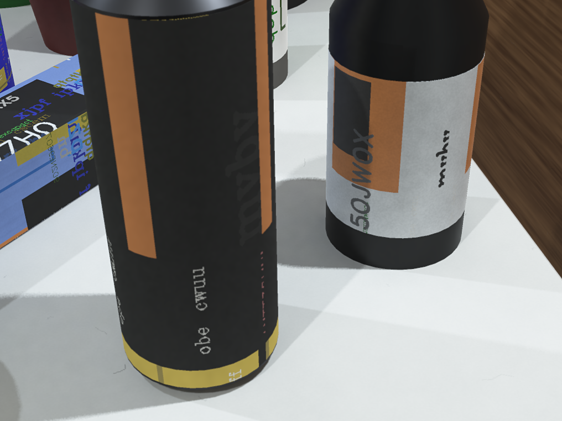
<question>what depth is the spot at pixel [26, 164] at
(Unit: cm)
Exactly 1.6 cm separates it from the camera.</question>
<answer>1.6 cm can't be right. It looks like about 35 cm.</answer>
